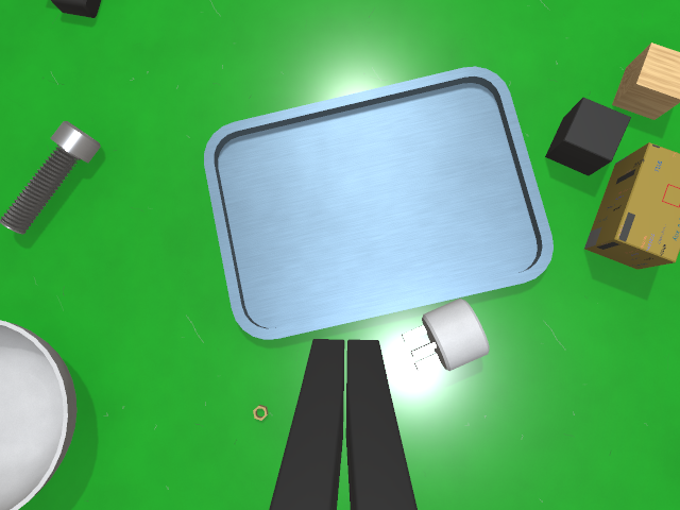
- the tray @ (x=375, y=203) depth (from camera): 37 centimetres.
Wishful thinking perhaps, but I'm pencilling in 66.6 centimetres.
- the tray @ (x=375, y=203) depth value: 37 centimetres.
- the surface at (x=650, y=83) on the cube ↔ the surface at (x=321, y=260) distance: 27 centimetres.
